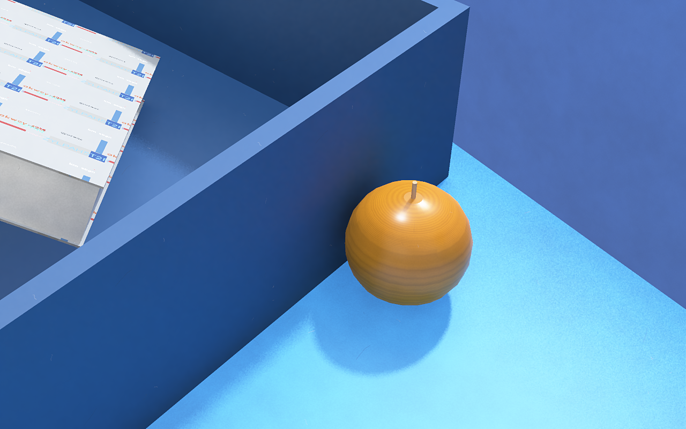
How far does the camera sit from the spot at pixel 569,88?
around 114.1 cm
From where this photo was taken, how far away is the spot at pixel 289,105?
around 74.8 cm
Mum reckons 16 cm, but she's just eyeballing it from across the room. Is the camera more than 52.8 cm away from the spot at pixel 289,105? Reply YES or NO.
YES
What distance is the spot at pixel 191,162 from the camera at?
around 70 cm
